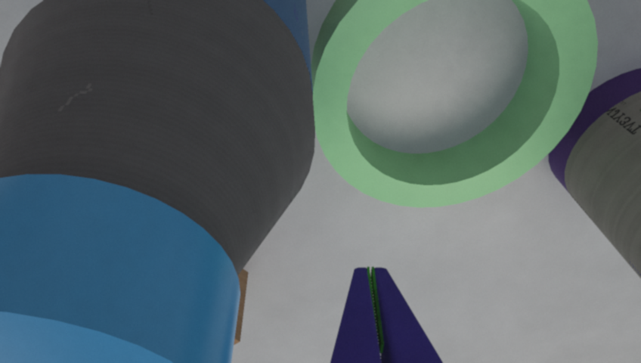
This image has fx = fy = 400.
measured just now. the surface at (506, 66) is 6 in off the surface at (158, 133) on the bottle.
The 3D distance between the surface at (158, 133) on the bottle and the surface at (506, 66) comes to 6 in.
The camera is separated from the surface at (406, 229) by 8 in.
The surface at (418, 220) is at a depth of 8 in.
